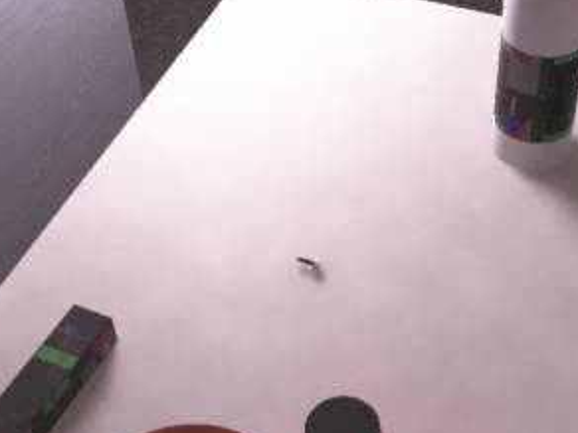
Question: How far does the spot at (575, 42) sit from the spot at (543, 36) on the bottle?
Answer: 1.4 inches

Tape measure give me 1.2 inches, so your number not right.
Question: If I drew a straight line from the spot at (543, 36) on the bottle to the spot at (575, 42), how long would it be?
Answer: 1.2 inches

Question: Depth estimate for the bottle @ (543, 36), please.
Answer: 36.2 inches

